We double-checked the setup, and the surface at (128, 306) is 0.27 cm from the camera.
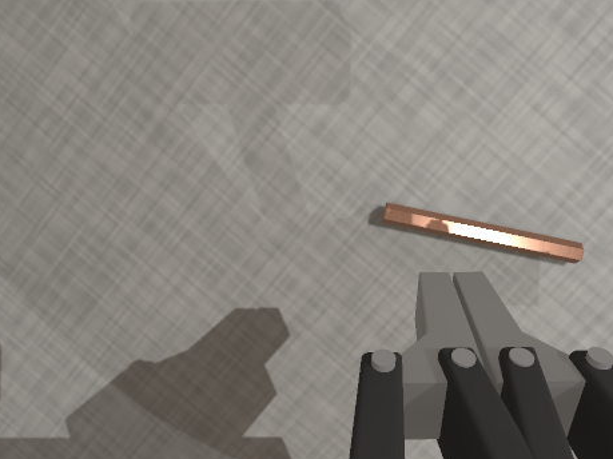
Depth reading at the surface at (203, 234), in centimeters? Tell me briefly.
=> It's about 20.7 cm away.
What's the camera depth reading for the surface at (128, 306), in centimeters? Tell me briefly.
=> I think there's been a mix-up: it looks like 21.7 cm, not 0.27 cm.
